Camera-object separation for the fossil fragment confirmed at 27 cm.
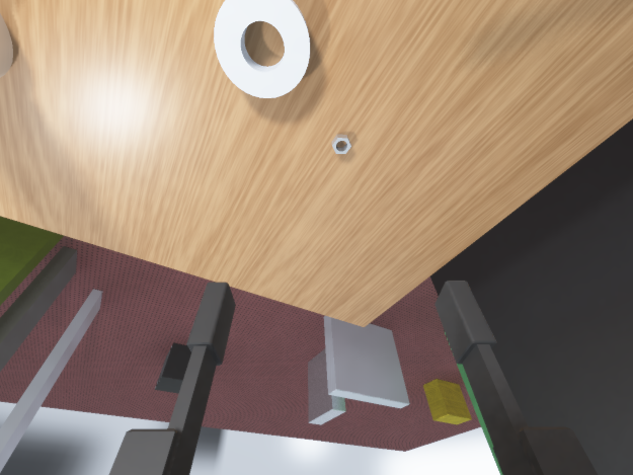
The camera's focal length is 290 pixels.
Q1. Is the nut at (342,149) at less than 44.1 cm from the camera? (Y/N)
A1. Y

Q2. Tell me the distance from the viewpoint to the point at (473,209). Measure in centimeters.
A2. 34.4

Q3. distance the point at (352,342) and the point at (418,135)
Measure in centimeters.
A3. 191.2

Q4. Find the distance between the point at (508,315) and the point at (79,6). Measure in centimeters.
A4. 74.5

